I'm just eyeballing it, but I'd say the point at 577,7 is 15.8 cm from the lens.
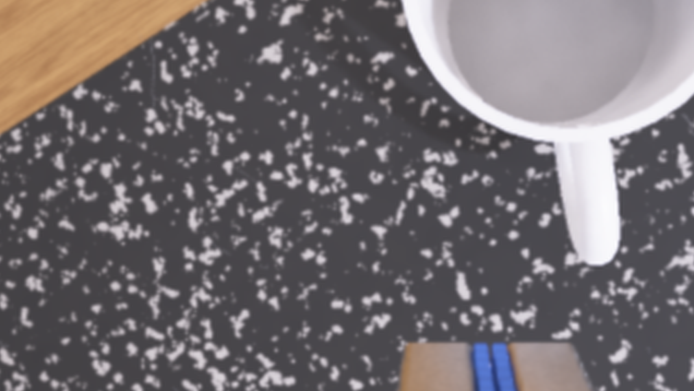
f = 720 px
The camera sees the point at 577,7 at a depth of 24.1 cm.
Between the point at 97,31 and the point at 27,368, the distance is 85.5 cm.
